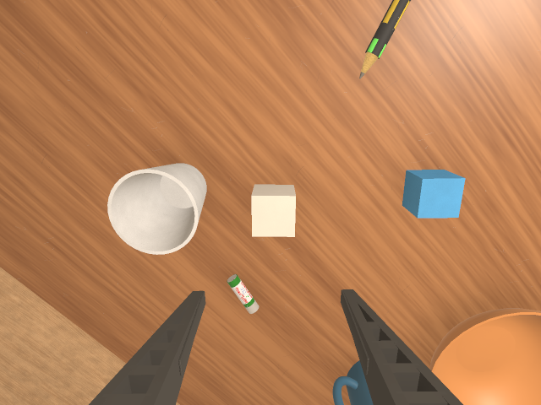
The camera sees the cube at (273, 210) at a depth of 0.302 m.
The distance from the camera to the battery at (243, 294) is 0.365 m.
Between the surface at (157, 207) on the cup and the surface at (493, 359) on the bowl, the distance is 0.451 m.
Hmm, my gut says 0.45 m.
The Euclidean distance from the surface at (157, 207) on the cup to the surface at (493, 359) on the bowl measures 0.451 m.
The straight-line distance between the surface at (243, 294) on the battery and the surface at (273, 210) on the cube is 0.122 m.
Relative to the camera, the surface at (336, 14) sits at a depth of 0.287 m.
